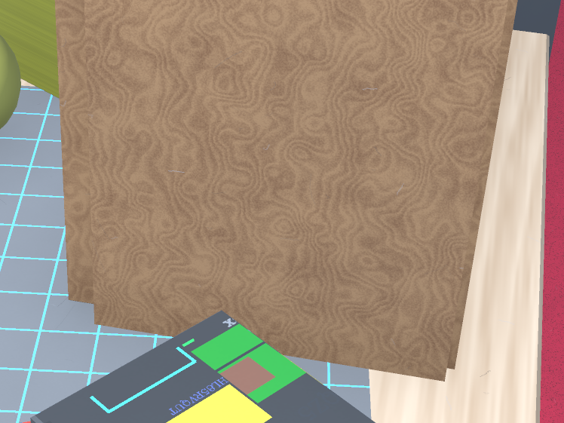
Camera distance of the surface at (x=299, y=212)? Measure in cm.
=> Estimated at 53.7 centimetres.
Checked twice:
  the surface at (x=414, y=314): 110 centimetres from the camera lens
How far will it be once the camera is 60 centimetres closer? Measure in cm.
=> That would be 50 centimetres.
